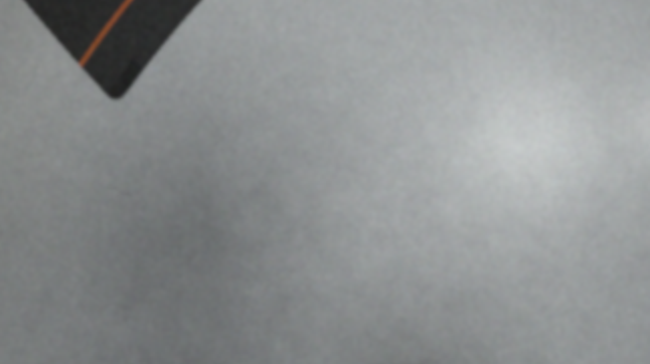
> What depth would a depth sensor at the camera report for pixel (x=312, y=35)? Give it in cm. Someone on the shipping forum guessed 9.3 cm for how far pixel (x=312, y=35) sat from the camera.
8.8 cm
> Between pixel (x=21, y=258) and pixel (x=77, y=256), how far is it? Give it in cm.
2.2 cm
